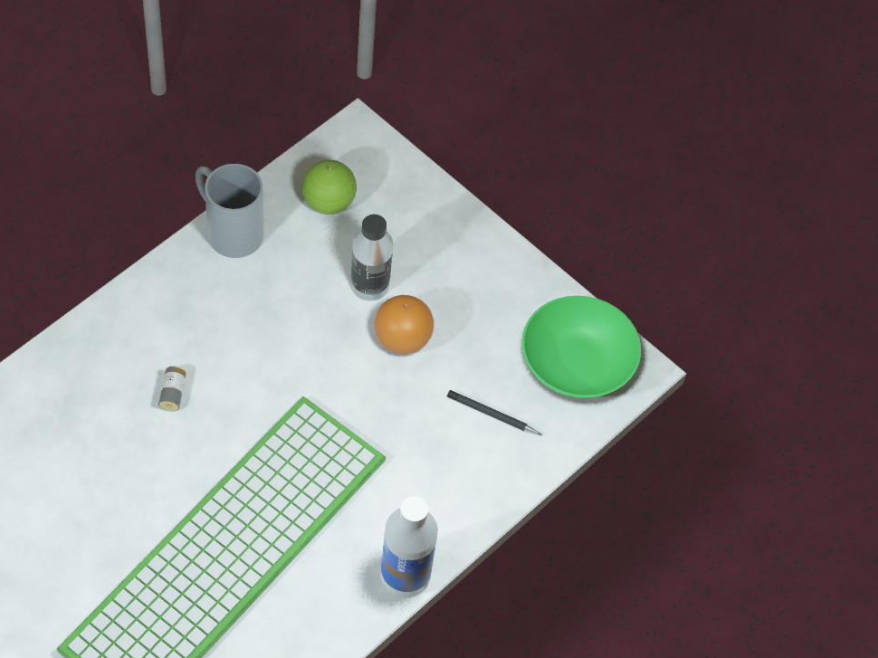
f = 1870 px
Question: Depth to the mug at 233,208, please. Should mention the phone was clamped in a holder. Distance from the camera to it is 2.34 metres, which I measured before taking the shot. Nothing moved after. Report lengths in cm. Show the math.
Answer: Distance ≈ 234.0 cm (as stated)
There's nothing to calculate: the depth is 234.0 cm.
